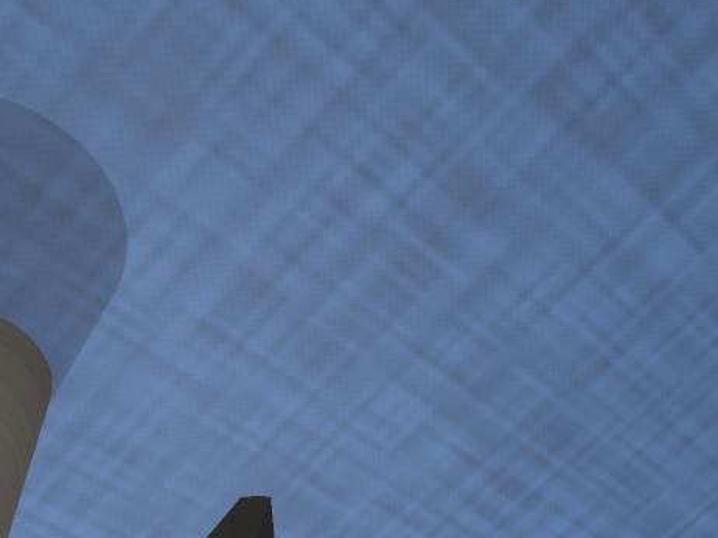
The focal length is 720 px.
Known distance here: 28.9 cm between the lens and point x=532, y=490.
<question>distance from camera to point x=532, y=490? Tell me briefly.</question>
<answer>28.9 cm, going by the figure you gave.</answer>
